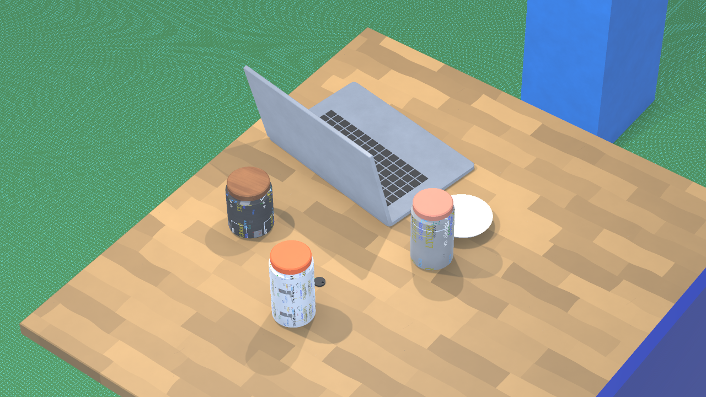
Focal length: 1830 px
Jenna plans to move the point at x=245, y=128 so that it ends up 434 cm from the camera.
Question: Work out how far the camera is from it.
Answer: about 476 cm

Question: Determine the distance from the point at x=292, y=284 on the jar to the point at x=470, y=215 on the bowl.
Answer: about 43 cm

